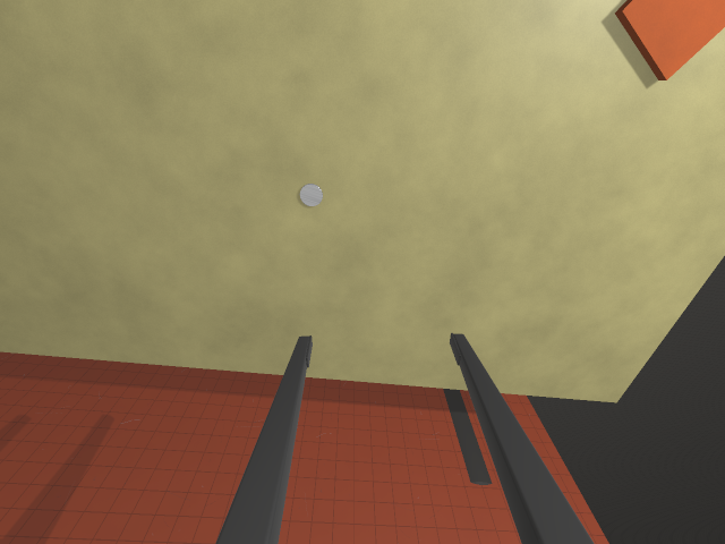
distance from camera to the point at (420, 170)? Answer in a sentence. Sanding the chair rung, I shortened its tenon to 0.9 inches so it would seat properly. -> Seen from the camera, the point at (420, 170) lies at a depth of 10.3 inches.
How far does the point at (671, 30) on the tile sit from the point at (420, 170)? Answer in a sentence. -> Measured in 3D, the distance from the point at (671, 30) on the tile to the point at (420, 170) is 7 inches.
